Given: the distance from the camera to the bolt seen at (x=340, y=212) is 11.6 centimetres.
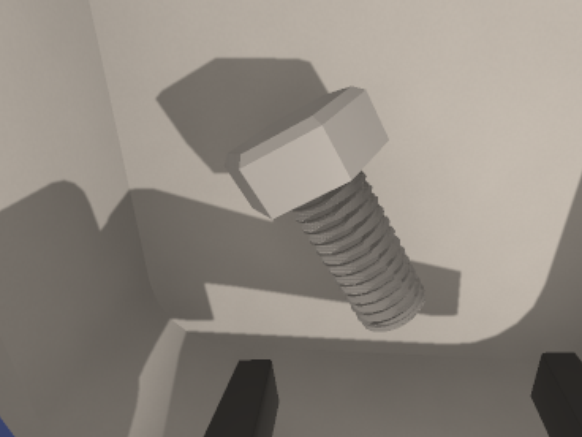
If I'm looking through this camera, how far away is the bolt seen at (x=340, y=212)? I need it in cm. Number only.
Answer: 11.6
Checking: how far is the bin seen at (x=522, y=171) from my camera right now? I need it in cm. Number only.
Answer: 13
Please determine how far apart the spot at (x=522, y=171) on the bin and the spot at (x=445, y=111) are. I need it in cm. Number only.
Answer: 3.5
